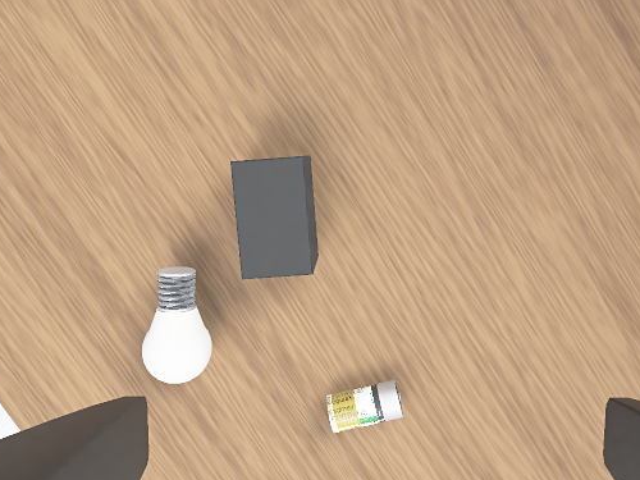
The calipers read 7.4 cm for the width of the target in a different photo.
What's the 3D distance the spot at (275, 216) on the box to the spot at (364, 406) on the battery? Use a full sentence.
A straight line from the spot at (275, 216) on the box to the spot at (364, 406) on the battery would be 15.1 cm long.
